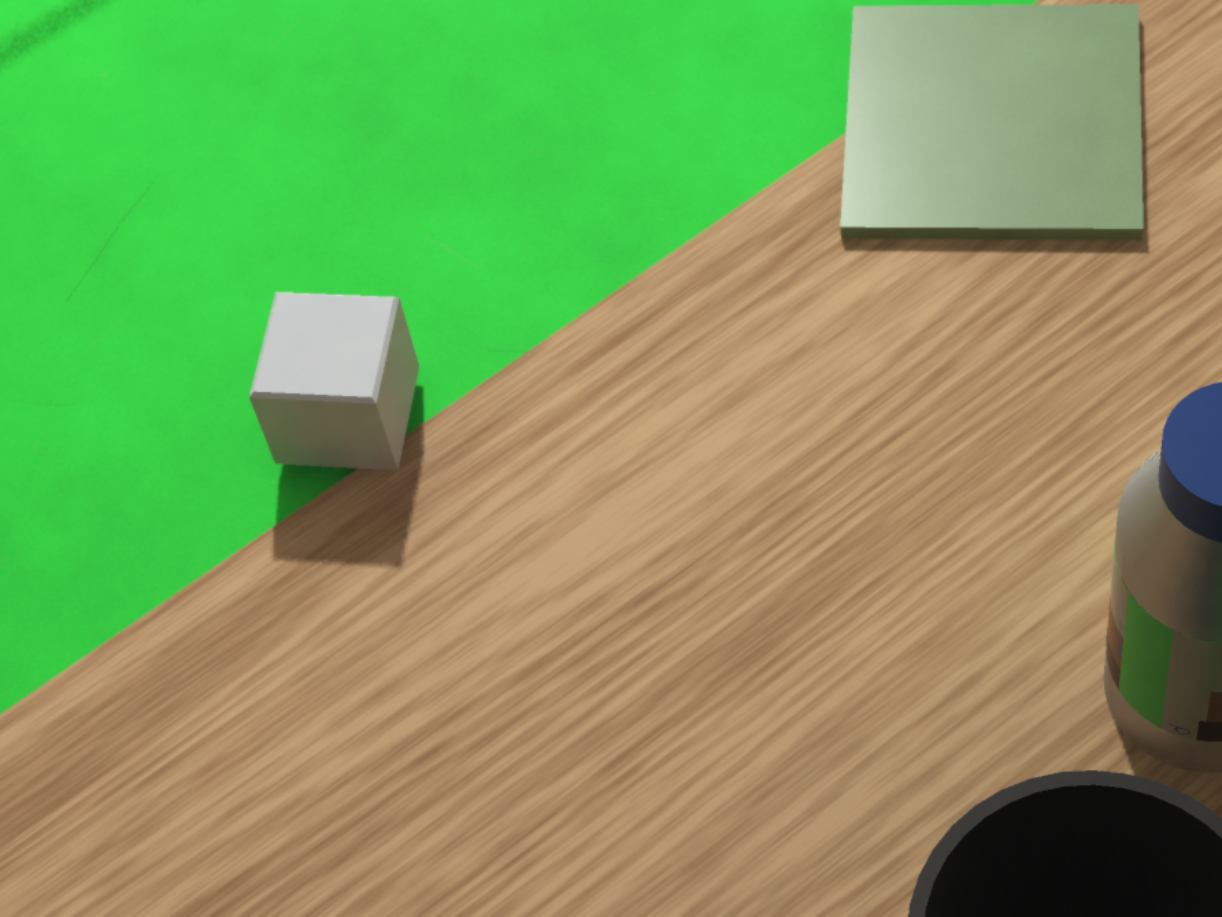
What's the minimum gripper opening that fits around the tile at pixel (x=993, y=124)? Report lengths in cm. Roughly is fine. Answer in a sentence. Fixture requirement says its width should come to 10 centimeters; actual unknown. The tile at pixel (x=993, y=124) measures 8 centimeters across.
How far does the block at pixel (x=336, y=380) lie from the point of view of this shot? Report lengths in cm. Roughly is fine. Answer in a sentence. The camera sees the block at pixel (x=336, y=380) at a depth of 64 centimeters.
